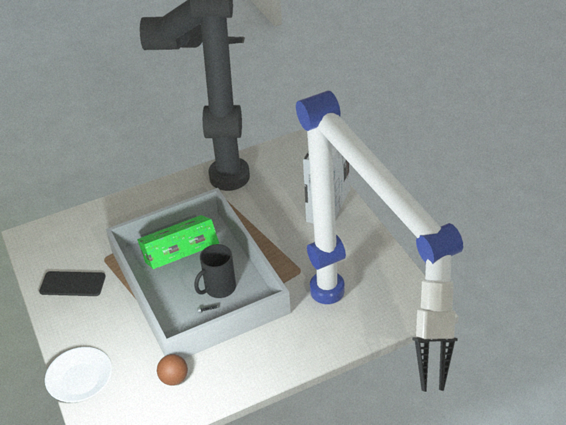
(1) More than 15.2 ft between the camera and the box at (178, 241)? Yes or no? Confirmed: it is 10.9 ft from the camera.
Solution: No
